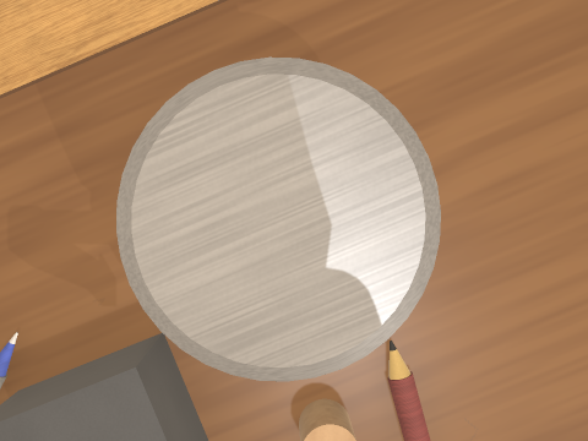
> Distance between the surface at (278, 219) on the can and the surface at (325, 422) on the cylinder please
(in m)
About 0.125 m, straight-line.
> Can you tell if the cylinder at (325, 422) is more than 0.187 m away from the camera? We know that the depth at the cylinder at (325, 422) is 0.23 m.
Yes
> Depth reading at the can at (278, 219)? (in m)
It's 0.129 m away.
